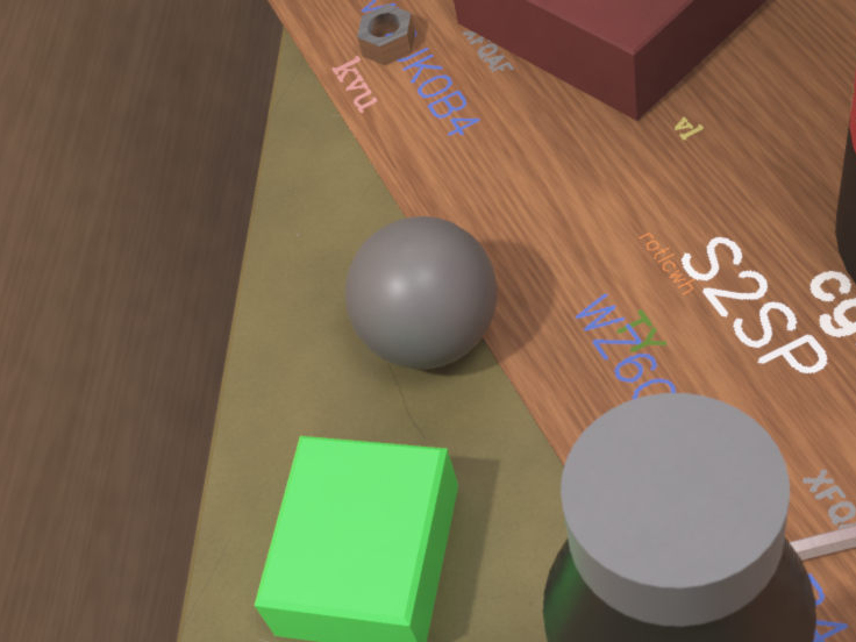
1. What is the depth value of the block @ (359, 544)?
31.8 cm
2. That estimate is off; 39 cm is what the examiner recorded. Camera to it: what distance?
39 cm
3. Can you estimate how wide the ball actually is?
4.7 cm
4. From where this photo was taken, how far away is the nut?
52.7 cm
